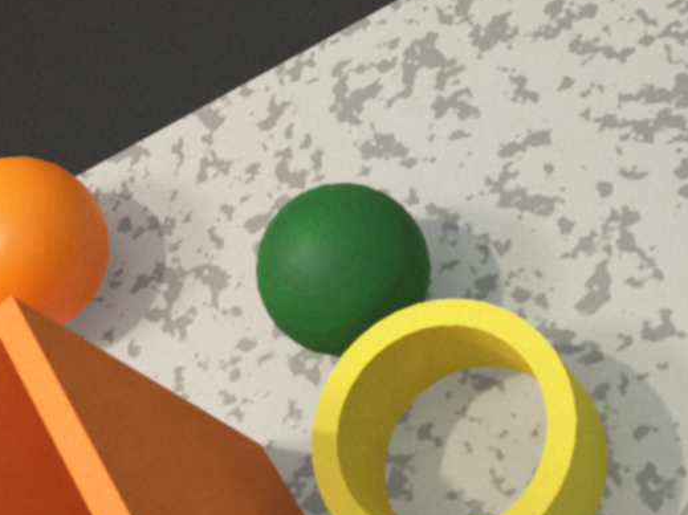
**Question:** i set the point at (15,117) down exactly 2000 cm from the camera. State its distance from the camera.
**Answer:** That 2000 cm doesn't fit this picture. I'd estimate 152.4 cm.

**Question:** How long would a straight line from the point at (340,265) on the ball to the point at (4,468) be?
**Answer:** Around 13.5 cm, point to point.

